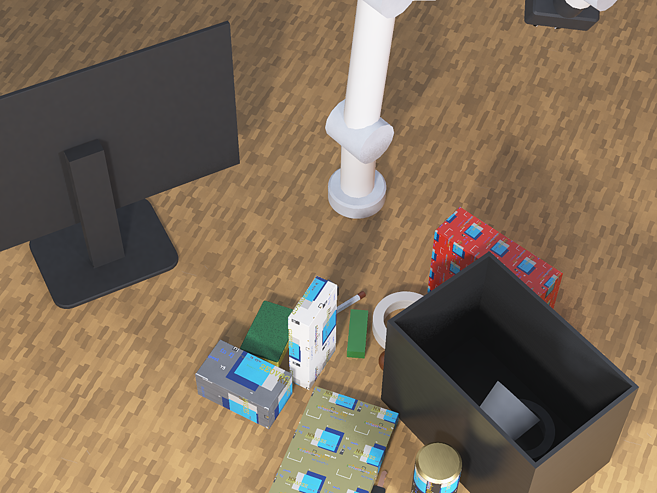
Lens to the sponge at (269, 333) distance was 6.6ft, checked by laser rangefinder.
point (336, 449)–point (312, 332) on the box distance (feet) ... 0.6
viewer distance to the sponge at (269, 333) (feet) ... 6.6
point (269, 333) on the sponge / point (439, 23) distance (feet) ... 2.7
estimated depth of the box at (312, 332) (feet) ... 6.1
